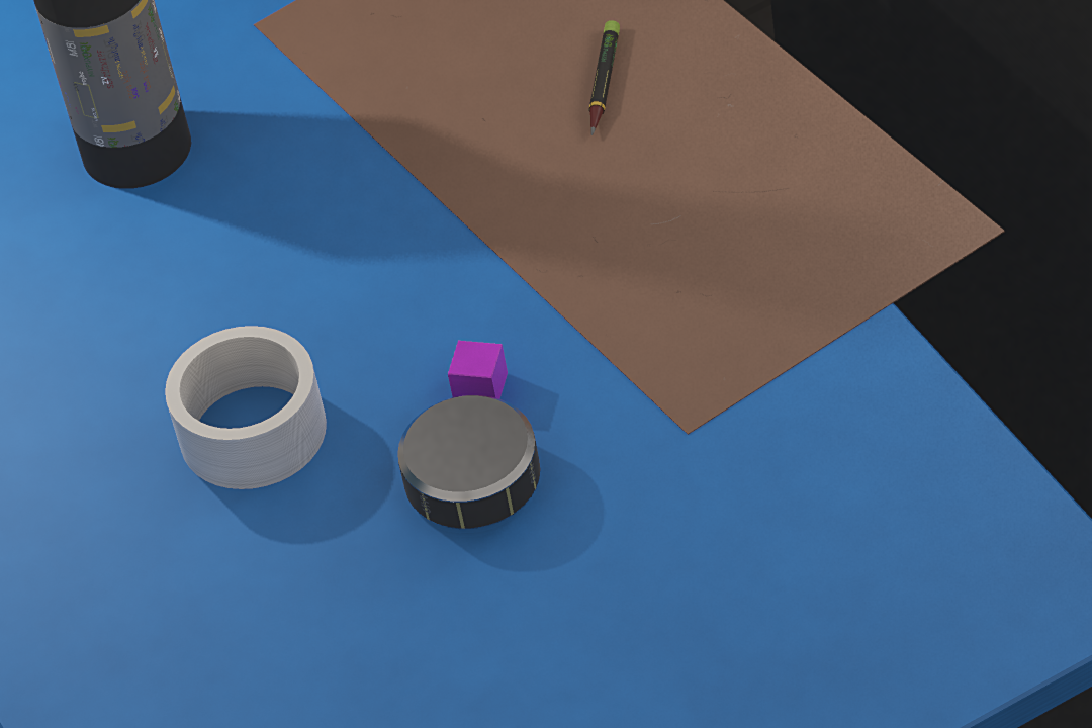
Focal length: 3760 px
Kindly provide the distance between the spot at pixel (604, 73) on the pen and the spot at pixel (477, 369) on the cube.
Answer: 0.29 m
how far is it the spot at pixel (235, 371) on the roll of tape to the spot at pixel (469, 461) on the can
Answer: 0.19 m
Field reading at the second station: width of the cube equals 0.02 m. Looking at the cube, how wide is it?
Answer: 0.02 m
